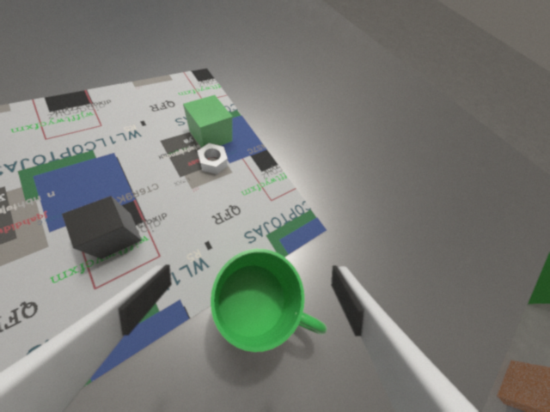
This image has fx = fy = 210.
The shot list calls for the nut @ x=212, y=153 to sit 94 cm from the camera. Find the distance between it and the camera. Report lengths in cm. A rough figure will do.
about 33 cm
